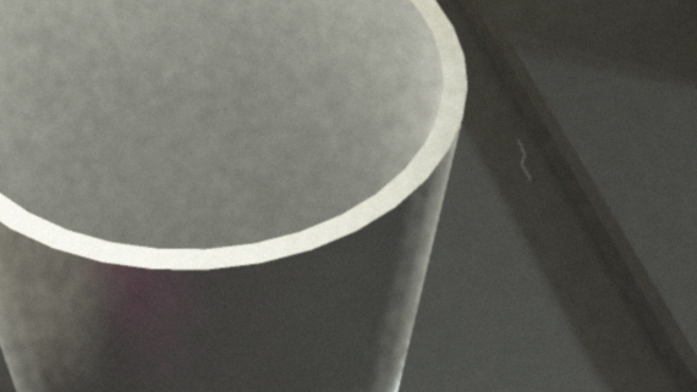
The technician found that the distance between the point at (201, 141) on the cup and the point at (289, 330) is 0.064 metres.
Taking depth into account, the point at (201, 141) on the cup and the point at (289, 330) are 0.064 metres apart.
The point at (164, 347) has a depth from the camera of 0.19 metres.
